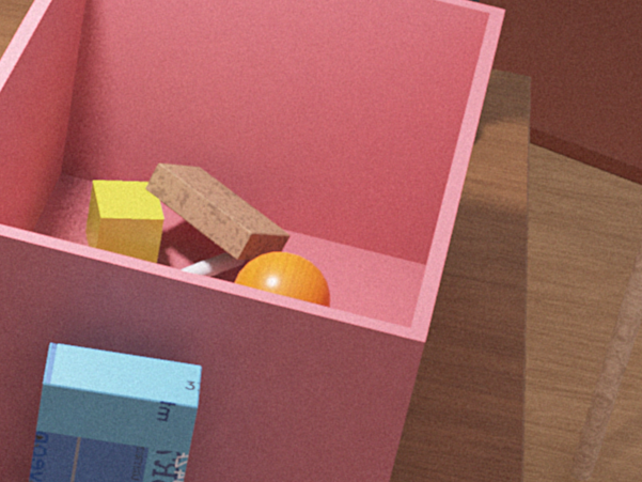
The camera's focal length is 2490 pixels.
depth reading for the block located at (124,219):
1.7 m.
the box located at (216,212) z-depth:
1.7 m.
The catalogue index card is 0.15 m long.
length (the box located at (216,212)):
0.1 m.
